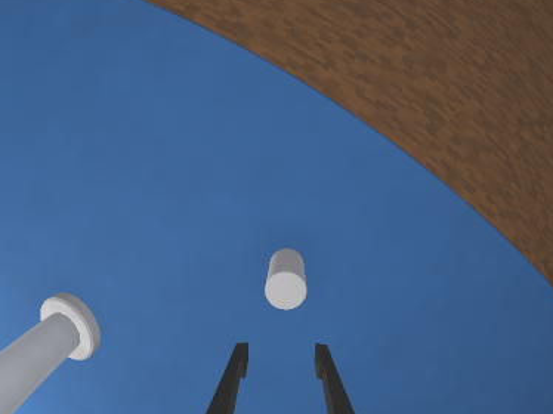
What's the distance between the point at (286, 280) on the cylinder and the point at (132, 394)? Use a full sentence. Taking depth into account, the point at (286, 280) on the cylinder and the point at (132, 394) are 299 mm apart.
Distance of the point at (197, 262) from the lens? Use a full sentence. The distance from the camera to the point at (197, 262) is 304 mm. Along the camera's viewing axis, the point at (197, 262) is 304 mm out.
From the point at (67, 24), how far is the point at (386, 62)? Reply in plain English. Straight-line distance, the point at (67, 24) to the point at (386, 62): 1131 mm.
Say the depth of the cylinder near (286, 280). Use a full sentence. The z-distance from the camera to the cylinder near (286, 280) is 233 mm.
